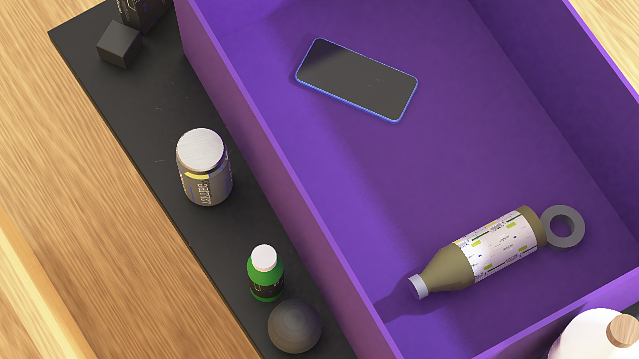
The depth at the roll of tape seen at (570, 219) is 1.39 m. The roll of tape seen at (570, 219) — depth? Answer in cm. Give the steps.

Distance ≈ 139.0 cm (your figure)
Answer: 139.0 cm
